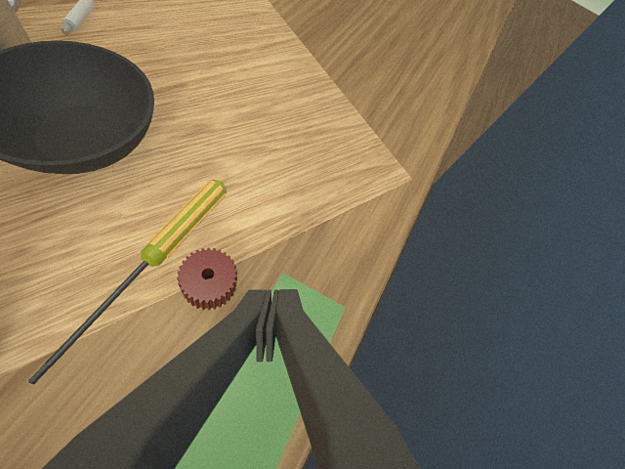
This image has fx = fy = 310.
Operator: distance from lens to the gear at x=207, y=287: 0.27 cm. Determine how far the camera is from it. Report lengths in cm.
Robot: About 19.1 cm, going by the photo. Is 0.27 cm a typo?
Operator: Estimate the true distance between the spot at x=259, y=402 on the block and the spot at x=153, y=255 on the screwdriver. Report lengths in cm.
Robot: 11.5 cm.
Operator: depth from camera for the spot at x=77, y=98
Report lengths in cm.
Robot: 24.4 cm.
